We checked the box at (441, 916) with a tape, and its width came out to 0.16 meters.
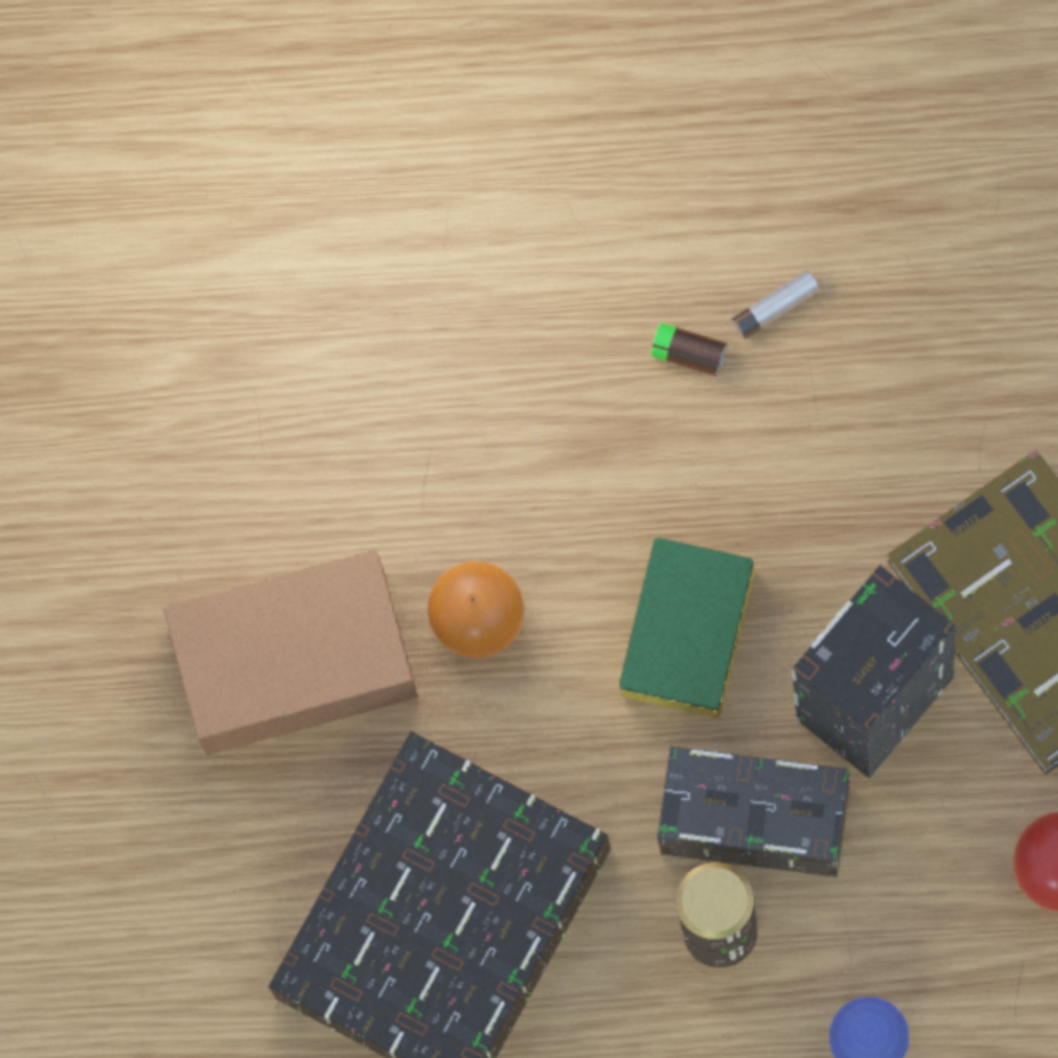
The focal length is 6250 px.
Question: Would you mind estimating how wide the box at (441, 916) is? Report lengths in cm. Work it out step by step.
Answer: Physical size = 16.0 cm (given)
Answer: 16.0 cm
